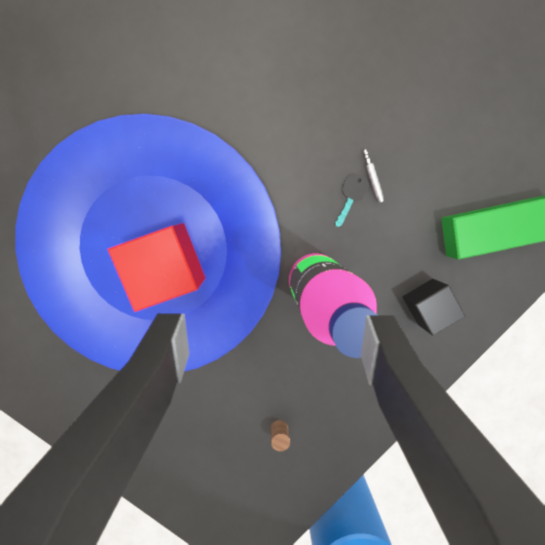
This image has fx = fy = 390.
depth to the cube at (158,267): 12.6 inches
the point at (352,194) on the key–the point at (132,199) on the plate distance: 8.1 inches
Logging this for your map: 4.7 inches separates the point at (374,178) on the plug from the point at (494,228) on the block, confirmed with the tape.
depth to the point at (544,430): 51.7 inches
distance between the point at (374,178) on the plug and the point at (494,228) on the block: 4.7 inches
